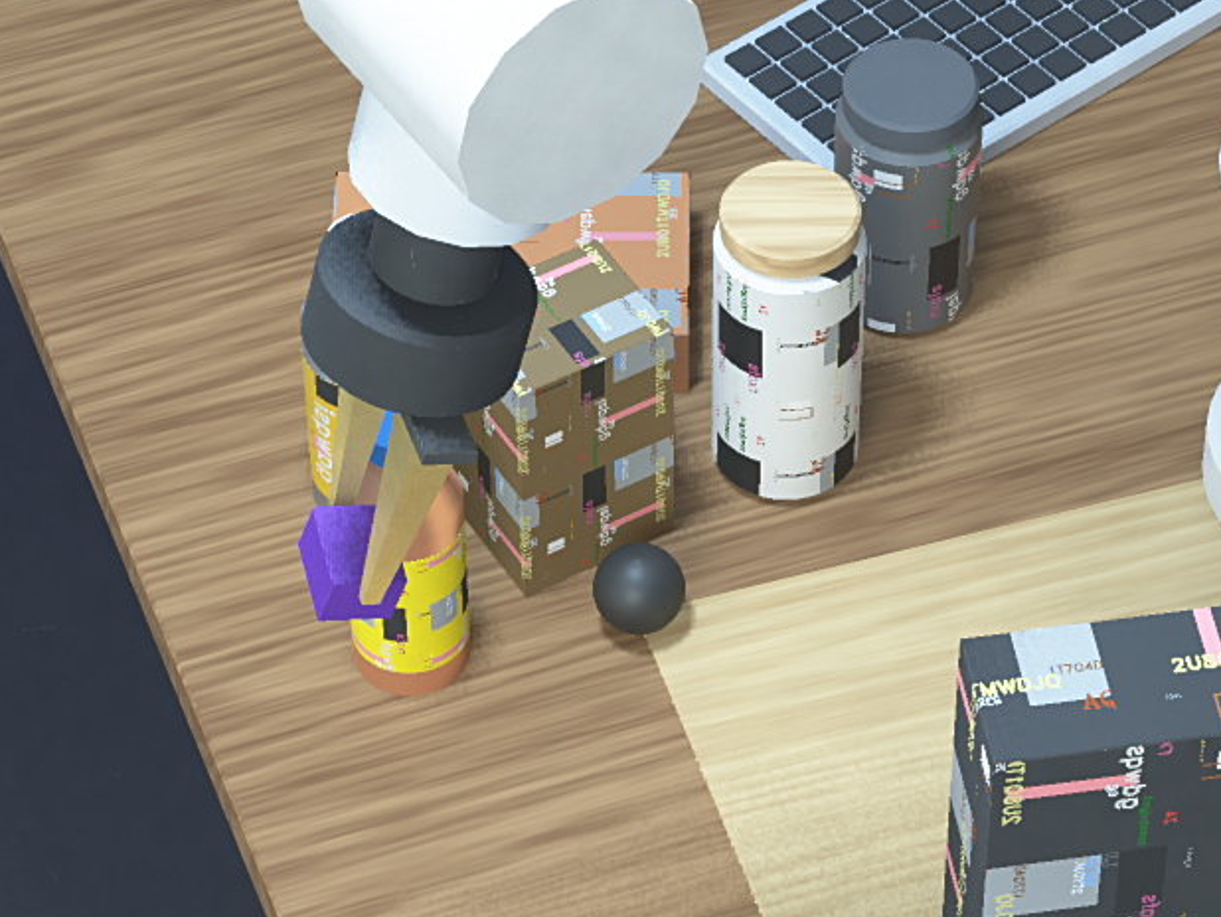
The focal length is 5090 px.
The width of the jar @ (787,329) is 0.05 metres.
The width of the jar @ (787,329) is 0.05 metres.
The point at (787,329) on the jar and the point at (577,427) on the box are 0.08 metres apart.
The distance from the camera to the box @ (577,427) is 1.7 metres.
